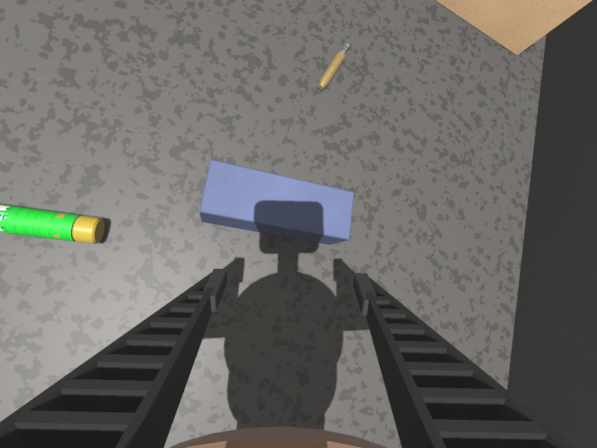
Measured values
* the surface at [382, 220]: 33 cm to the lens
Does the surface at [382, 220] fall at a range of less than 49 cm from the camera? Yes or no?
yes
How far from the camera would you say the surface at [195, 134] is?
The camera is 29 cm from the surface at [195, 134].
